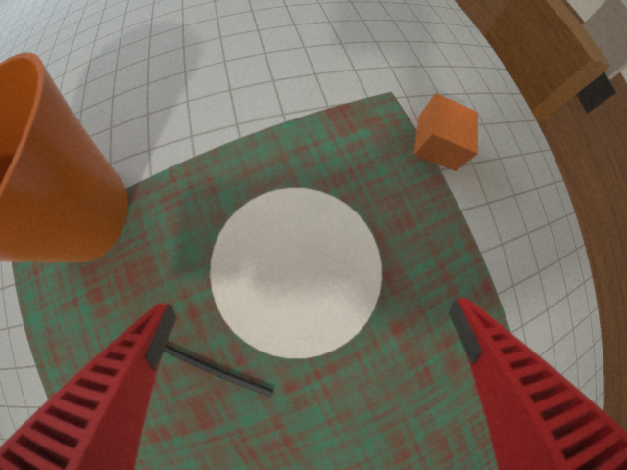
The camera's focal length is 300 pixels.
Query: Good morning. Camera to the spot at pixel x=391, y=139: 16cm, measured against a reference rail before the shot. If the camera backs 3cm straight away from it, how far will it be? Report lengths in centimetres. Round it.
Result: 19cm.
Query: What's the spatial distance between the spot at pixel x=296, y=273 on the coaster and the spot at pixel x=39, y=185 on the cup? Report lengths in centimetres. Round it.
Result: 11cm.
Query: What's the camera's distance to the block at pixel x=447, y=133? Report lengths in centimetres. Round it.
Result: 14cm.
